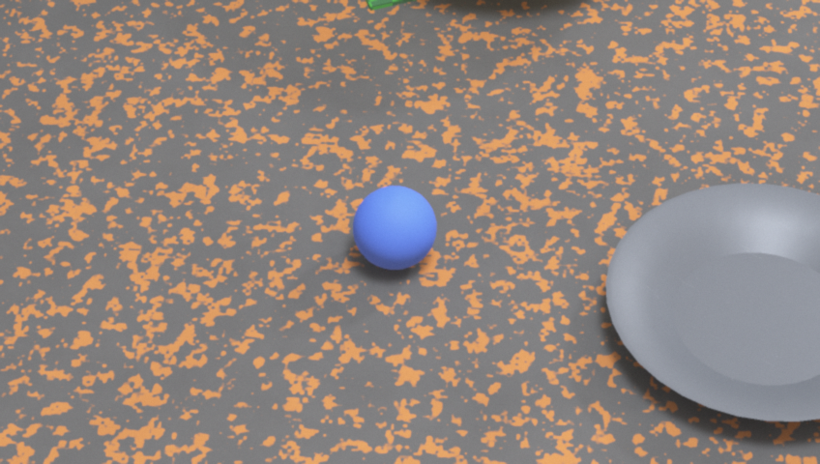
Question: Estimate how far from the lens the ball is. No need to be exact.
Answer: Roughly 86 cm.

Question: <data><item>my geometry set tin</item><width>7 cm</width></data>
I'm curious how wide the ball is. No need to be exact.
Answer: Roughly 4 cm.

